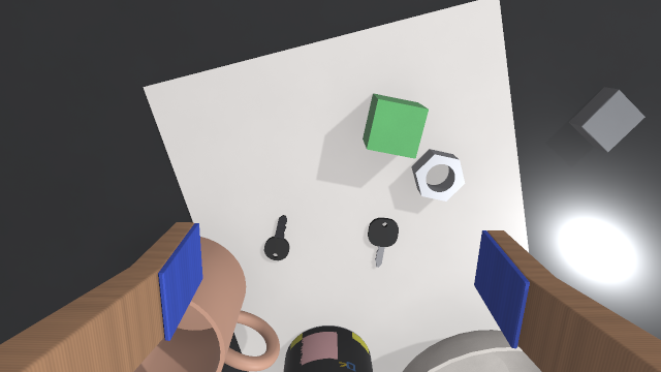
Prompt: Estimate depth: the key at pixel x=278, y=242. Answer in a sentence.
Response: The camera is separated from the key at pixel x=278, y=242 by 34.5 cm.

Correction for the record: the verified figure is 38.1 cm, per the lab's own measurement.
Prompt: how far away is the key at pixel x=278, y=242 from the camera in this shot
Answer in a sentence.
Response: The depth of the key at pixel x=278, y=242 is 38.1 cm.

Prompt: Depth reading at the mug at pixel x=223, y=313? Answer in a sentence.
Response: Along the camera's viewing axis, the mug at pixel x=223, y=313 is 32.5 cm out.

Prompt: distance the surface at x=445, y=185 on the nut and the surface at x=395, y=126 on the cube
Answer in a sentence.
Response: Going straight from the surface at x=445, y=185 on the nut to the surface at x=395, y=126 on the cube covers 7.7 cm.

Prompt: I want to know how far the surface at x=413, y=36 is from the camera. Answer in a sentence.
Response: In camera coordinates, the surface at x=413, y=36 has a depth of 33.4 cm.

